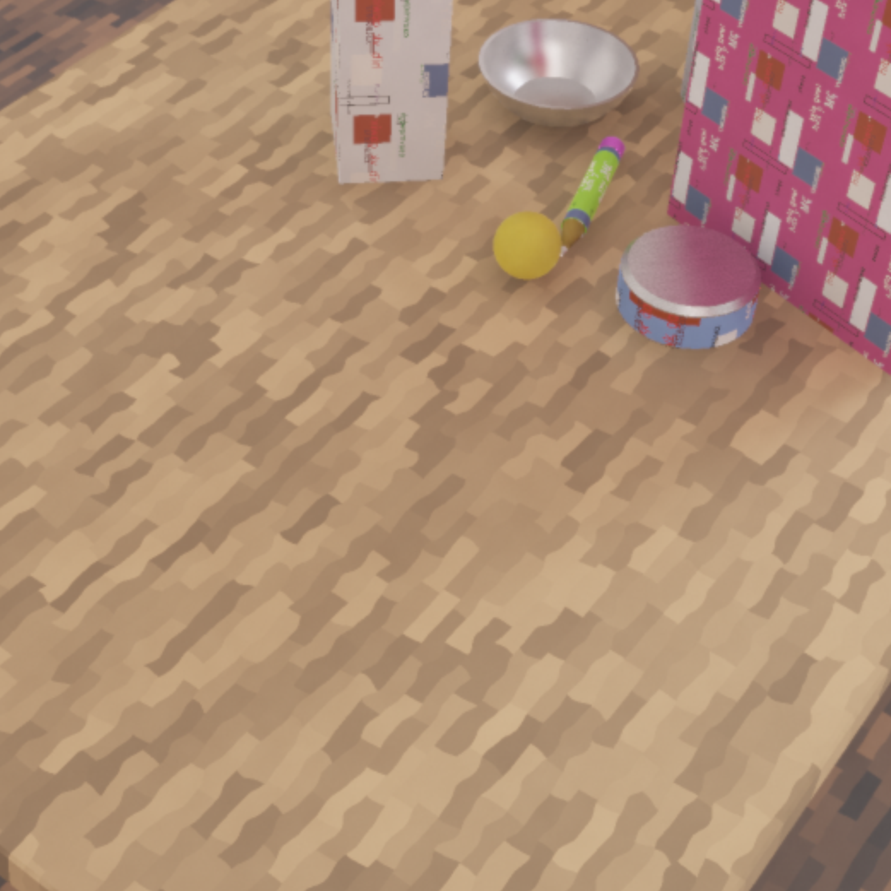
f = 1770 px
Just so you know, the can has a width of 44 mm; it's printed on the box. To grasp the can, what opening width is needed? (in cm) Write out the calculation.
Physical span = 4.4 cm (your figure)
No estimate is needed, so the answer is 4.4 cm.
